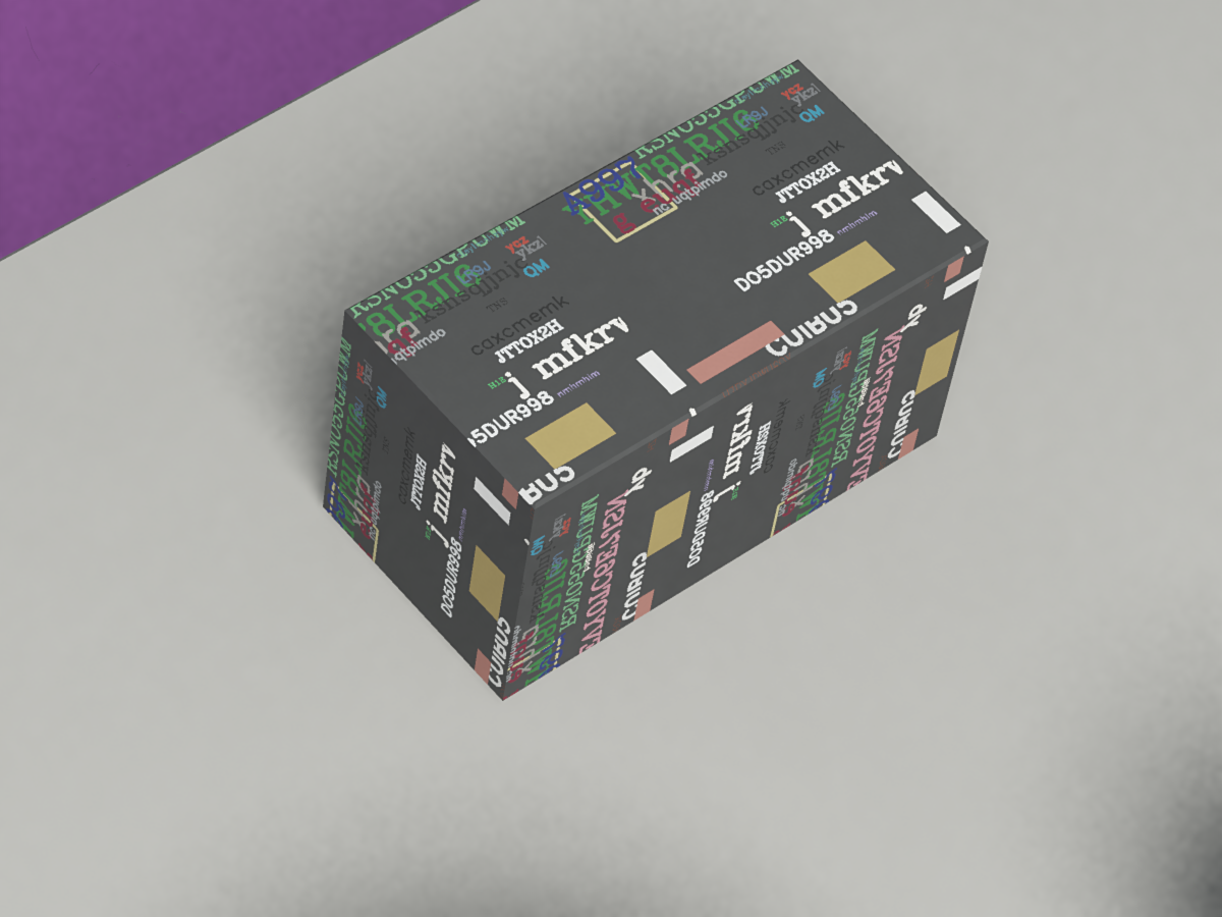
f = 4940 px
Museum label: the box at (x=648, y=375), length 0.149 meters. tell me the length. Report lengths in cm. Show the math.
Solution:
Actual size = 14.9 cm (your figure)
There's nothing to calculate: the length is 14.9 cm.
